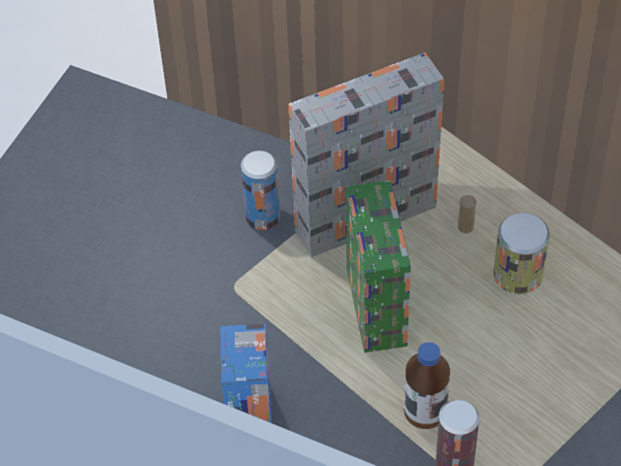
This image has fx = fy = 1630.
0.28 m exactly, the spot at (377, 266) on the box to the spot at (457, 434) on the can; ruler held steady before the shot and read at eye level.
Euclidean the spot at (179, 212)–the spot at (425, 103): 0.5 m.
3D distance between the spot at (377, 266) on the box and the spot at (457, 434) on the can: 0.28 m.
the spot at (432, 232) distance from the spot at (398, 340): 0.24 m.
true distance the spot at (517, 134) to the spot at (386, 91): 0.65 m.
